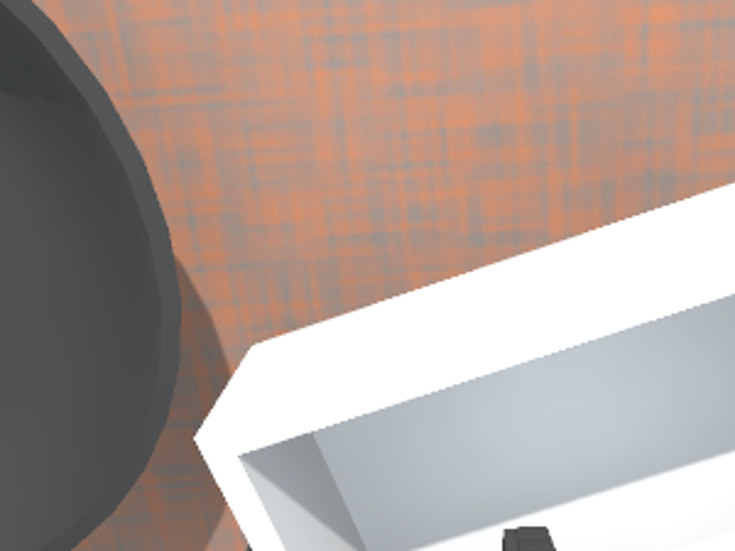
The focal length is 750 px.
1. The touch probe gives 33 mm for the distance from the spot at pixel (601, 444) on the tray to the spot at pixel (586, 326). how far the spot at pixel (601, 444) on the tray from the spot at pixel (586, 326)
33 mm
